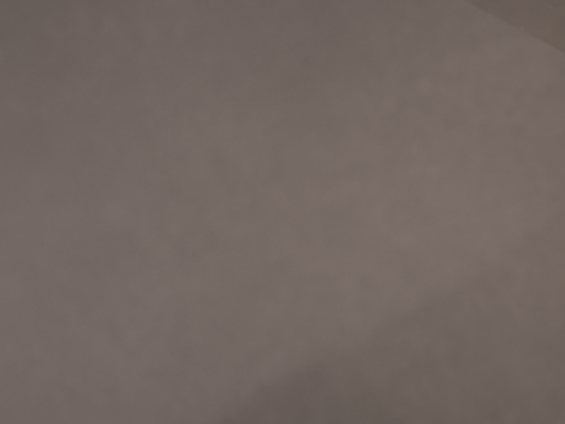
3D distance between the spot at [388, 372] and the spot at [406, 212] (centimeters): 9.2
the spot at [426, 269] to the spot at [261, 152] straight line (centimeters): 11.7
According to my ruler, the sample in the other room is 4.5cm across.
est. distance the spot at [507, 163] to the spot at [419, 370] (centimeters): 14.4
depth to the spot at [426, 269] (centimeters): 26.5
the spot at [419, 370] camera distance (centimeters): 24.2
